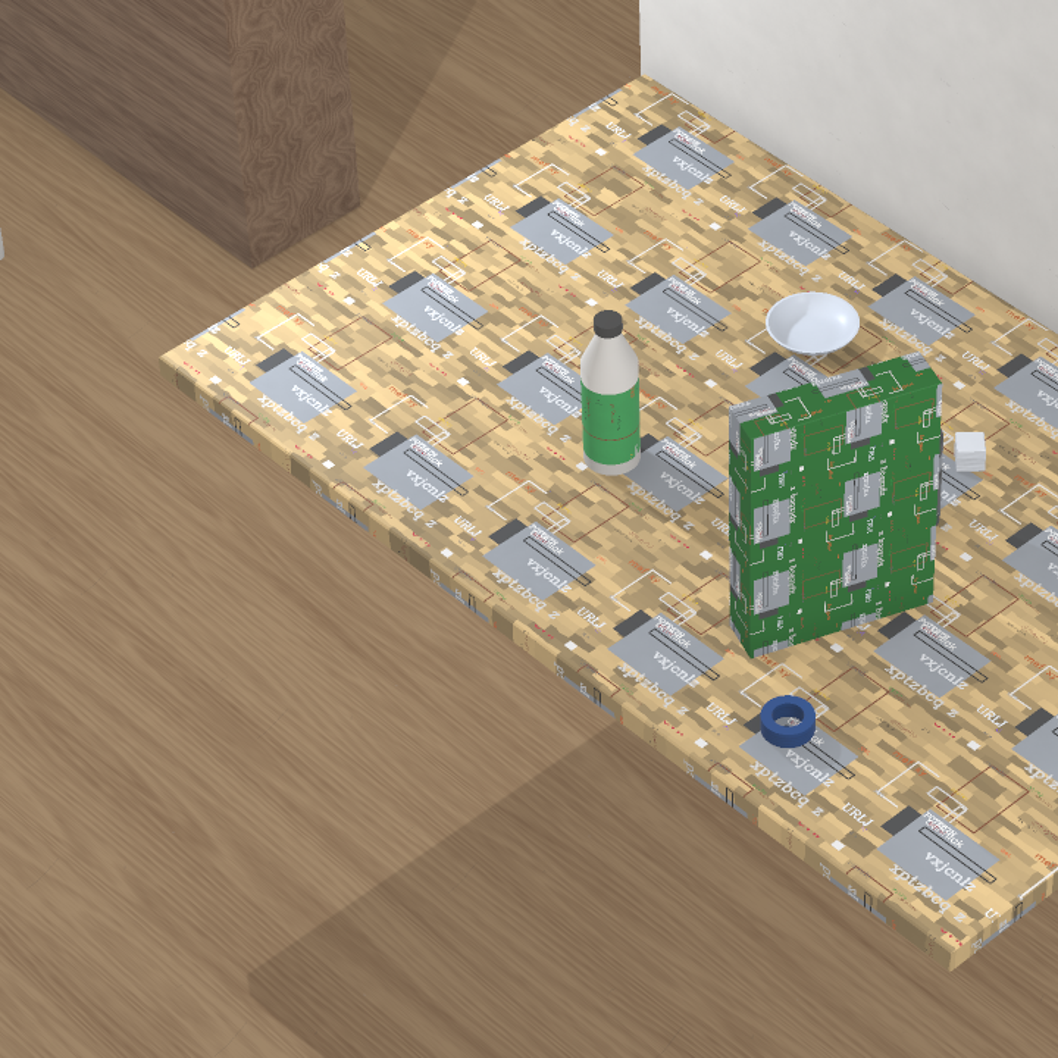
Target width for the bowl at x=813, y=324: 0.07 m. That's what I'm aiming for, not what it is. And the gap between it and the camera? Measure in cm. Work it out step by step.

True size ≈ 10.1 cm
Opposite edges: (766, 324), (858, 324)
Apparent size = 858 - 766 = 92 px
Focal length ≈ 4100 px
Depth = focal length · true size / apparent size = 4100 · 10.1 / 92 = 450.1 cm
